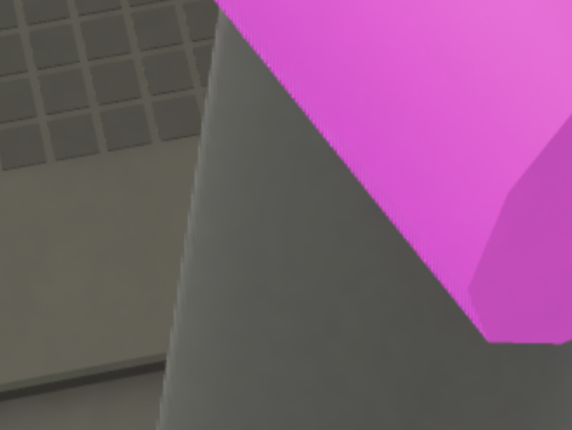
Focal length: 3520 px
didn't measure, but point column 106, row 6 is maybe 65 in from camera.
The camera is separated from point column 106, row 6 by 50 in.
